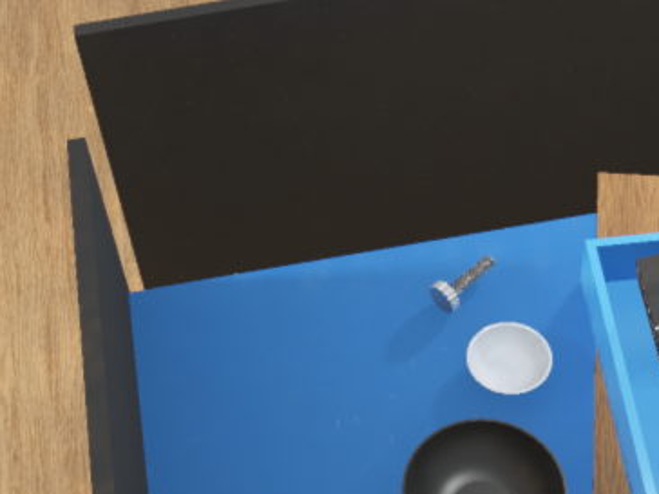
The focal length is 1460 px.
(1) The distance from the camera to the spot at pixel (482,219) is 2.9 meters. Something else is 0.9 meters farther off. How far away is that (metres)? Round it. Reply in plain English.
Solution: Going by the figure you gave, it's 3.8 meters.
